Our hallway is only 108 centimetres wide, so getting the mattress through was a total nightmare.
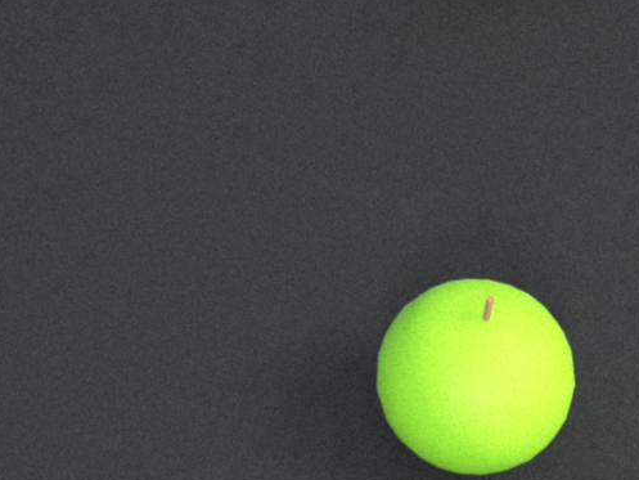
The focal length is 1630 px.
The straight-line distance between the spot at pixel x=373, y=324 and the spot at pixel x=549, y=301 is 7 centimetres.
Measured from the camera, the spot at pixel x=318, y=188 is 65 centimetres away.
